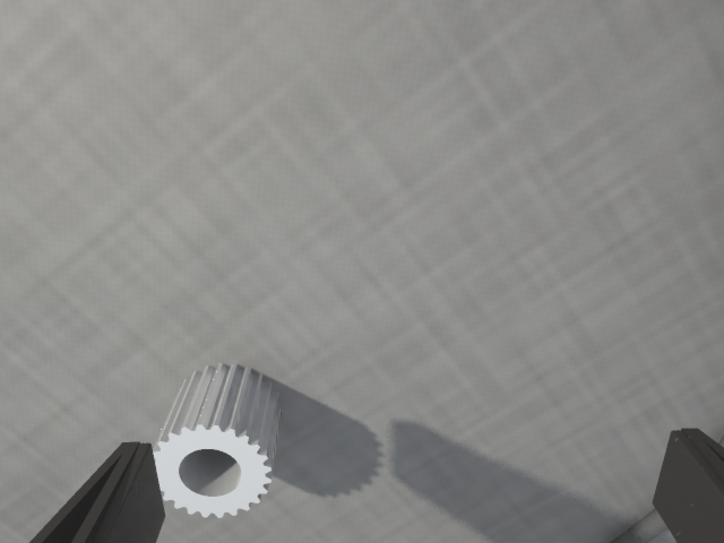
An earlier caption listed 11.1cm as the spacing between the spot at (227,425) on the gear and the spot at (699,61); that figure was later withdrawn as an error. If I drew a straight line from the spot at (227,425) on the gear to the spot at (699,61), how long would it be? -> 11.9cm.
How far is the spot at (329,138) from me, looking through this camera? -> 11.5cm.
